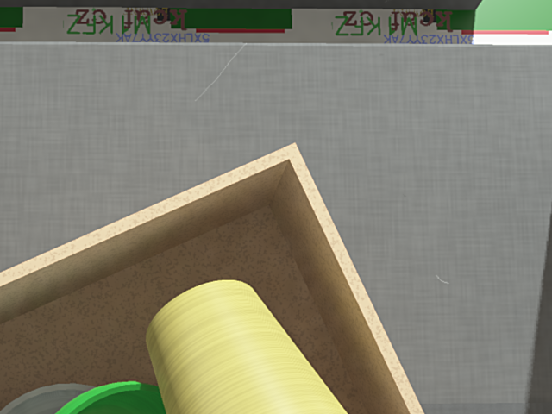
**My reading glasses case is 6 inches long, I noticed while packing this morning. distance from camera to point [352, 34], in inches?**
approximately 61.7 inches

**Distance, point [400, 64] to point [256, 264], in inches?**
approximately 5.5 inches

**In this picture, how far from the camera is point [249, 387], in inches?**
approximately 28.3 inches

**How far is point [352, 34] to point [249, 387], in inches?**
approximately 35 inches

